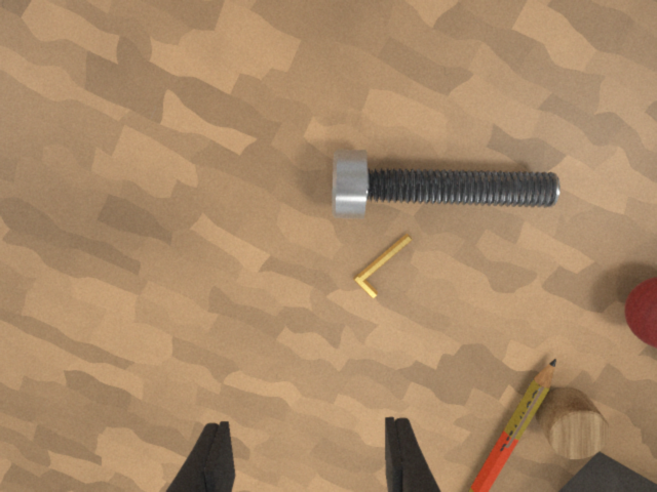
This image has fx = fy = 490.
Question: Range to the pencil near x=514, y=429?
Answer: It's 265 millimeters away.

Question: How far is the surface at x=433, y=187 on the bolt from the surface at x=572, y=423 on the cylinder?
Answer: My estimate is 145 millimeters.

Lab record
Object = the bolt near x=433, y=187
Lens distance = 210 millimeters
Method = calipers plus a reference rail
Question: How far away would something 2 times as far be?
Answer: That would be 420 millimeters.

